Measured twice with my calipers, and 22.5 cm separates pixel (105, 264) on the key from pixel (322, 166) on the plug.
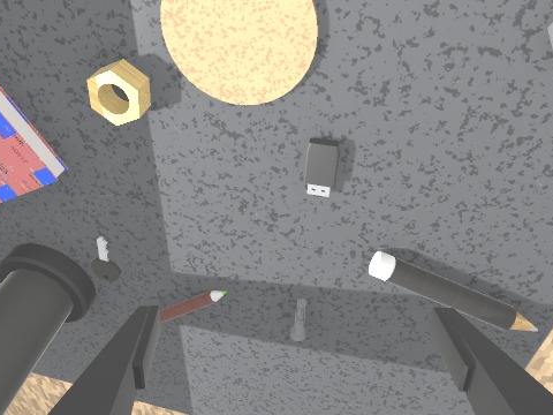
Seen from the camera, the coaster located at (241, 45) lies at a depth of 25.8 cm.
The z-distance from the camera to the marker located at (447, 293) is 32.6 cm.
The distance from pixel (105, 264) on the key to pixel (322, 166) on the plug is 22.5 cm.
